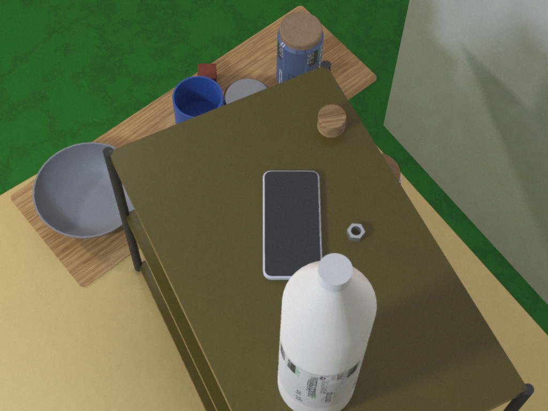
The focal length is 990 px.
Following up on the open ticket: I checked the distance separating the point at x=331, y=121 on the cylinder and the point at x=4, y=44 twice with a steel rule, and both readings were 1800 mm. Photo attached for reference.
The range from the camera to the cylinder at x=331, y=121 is 1441 mm.
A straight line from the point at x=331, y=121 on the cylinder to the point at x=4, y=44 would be 1800 mm long.
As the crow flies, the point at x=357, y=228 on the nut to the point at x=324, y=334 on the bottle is 385 mm.
